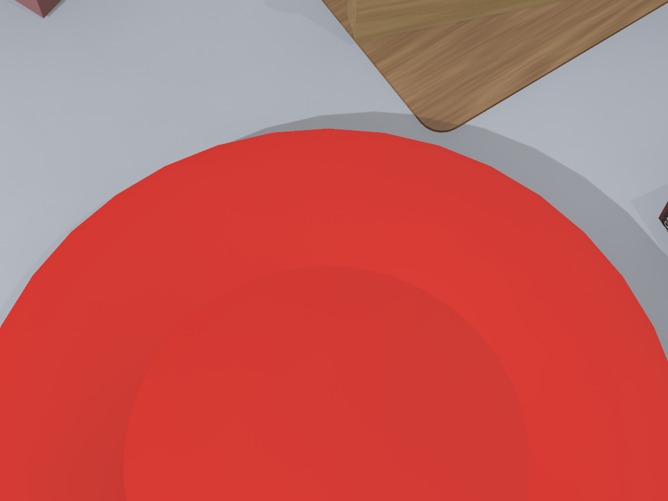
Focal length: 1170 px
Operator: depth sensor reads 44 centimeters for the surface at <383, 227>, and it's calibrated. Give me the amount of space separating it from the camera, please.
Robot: 44 centimeters
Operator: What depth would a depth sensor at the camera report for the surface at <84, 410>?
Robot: roughly 41.1 centimeters
